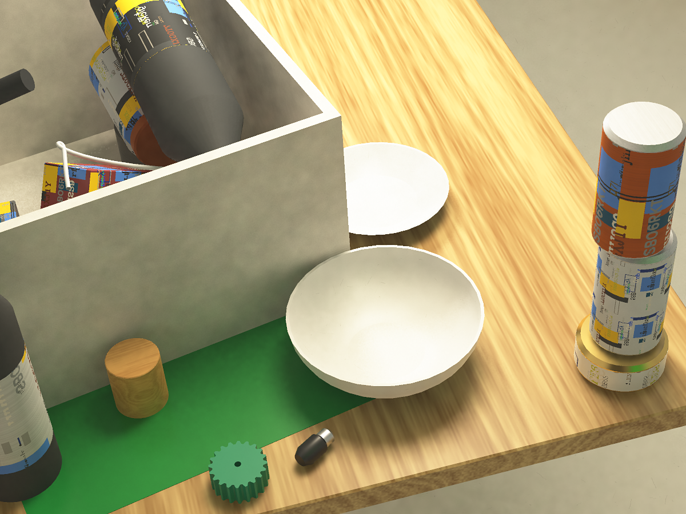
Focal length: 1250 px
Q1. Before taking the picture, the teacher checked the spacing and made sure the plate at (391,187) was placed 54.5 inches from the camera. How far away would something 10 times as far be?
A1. 545 inches

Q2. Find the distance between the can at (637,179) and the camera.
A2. 39.2 inches

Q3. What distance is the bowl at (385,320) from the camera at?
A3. 48.5 inches

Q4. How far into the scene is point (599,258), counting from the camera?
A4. 43 inches

